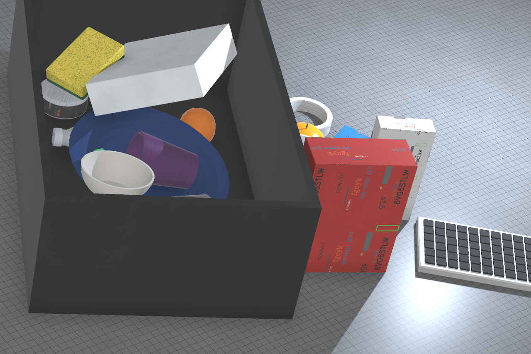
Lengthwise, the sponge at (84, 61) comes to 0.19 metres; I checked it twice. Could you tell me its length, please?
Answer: The longest visible dimension of the sponge at (84, 61) is 0.19 metres.
